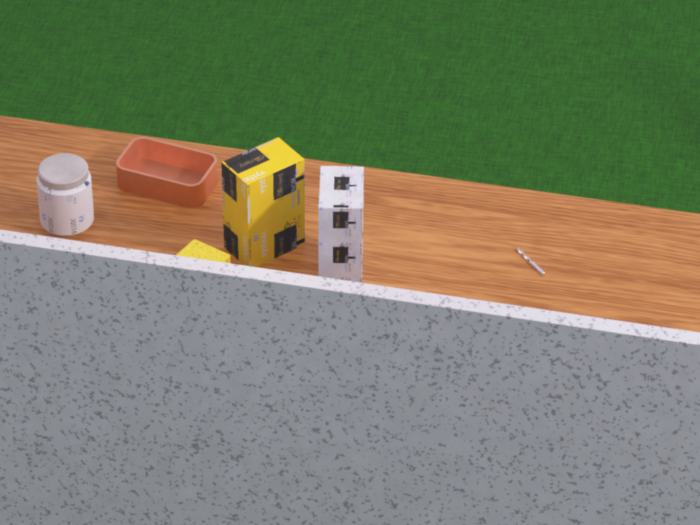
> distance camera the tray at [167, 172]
About 3.8 meters.
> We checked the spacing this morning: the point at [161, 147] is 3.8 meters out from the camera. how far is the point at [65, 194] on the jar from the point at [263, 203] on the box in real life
About 0.29 meters.
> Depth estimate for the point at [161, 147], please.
3.8 meters.
